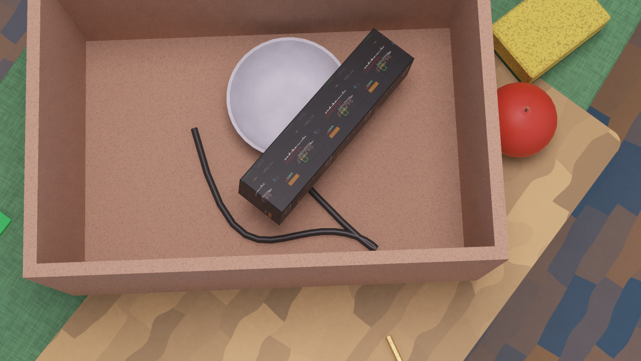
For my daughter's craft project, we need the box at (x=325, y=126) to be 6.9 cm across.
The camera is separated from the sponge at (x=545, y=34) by 98 cm.
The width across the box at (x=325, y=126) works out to 5.2 cm.
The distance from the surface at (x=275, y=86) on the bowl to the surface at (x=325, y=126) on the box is 10.9 cm.
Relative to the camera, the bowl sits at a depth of 100.1 cm.
